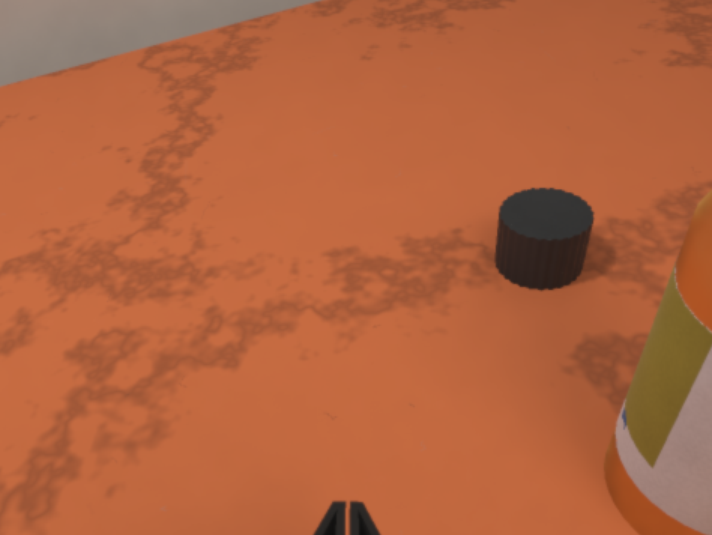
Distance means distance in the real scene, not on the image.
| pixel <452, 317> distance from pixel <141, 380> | 10.8 centimeters |
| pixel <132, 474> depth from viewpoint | 16.5 centimeters |
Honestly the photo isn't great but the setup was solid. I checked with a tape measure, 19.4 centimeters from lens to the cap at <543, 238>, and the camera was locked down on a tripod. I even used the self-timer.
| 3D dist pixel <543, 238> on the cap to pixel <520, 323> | 2.9 centimeters |
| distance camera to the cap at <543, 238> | 19.4 centimeters |
